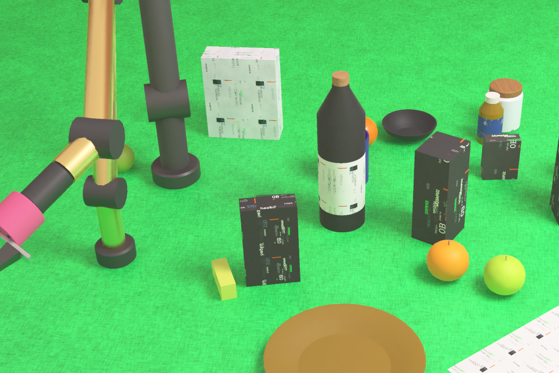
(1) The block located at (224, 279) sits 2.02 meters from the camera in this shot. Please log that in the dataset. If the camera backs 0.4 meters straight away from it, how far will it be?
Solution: 2.42 meters.
